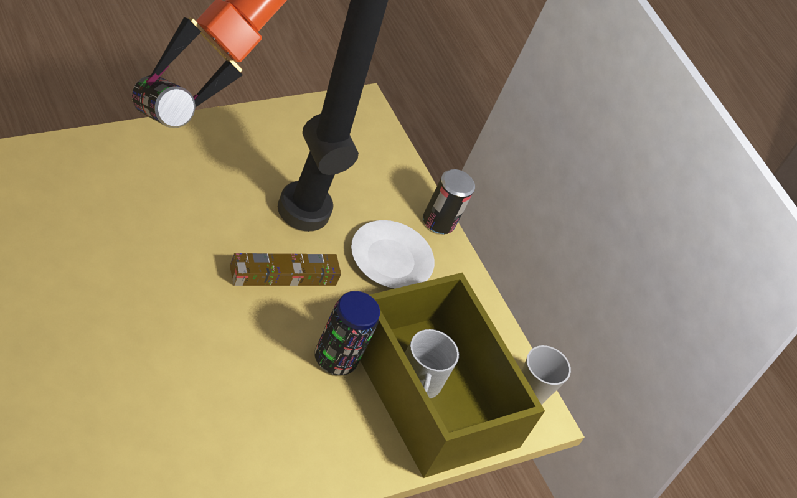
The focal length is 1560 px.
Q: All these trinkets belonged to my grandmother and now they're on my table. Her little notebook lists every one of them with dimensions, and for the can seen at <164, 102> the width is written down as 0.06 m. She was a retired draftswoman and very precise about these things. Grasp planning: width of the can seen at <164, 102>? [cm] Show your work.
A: True span ~ 6.0 cm (given)
So the width is 6.0 cm.
